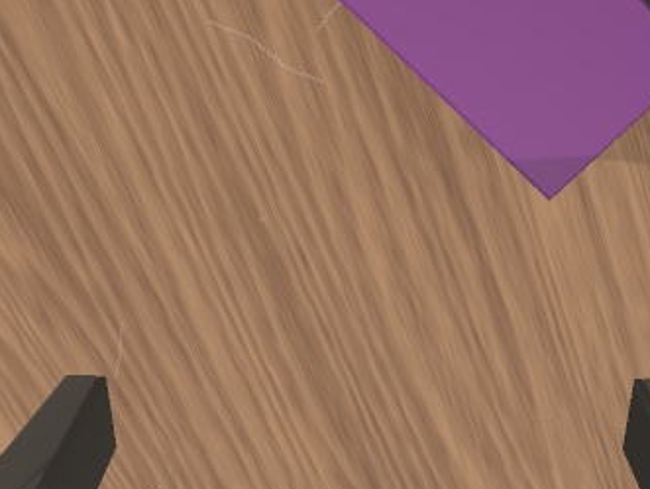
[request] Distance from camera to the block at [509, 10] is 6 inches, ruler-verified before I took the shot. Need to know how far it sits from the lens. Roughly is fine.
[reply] 6 inches
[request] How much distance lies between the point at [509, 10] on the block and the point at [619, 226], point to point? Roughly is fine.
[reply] ~3 inches
